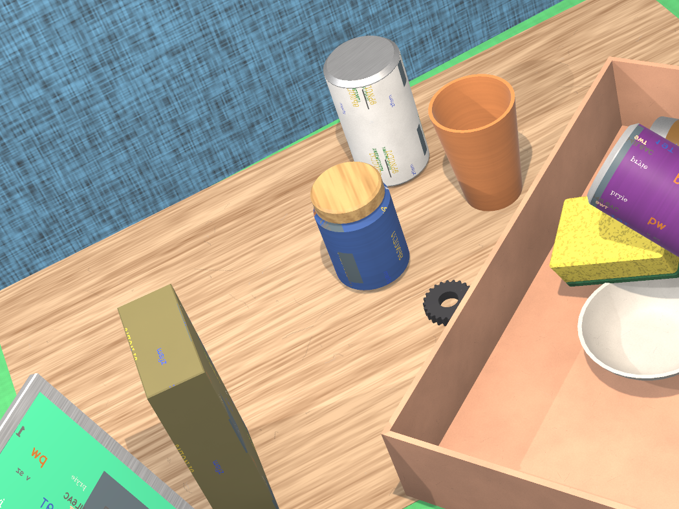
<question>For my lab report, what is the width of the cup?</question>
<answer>Maybe 2.4 in.</answer>
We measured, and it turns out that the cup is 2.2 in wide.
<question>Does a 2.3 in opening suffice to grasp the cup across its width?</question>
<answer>Yes</answer>
